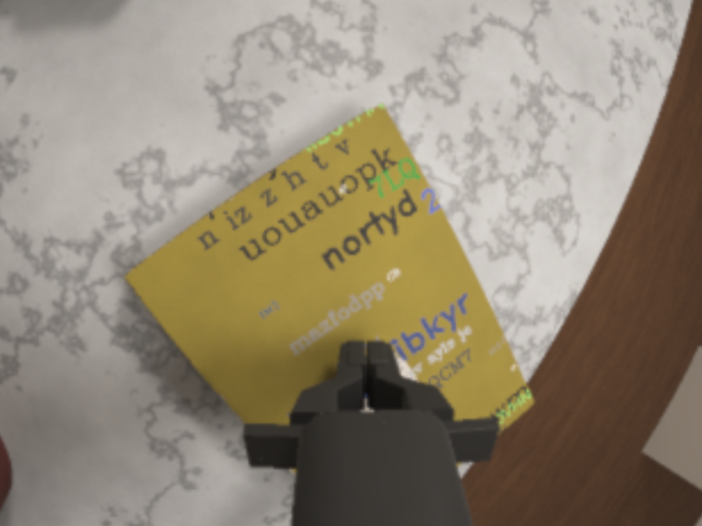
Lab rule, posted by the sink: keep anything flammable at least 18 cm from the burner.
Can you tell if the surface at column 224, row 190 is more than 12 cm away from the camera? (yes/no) yes
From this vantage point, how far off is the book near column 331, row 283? 18.5 cm
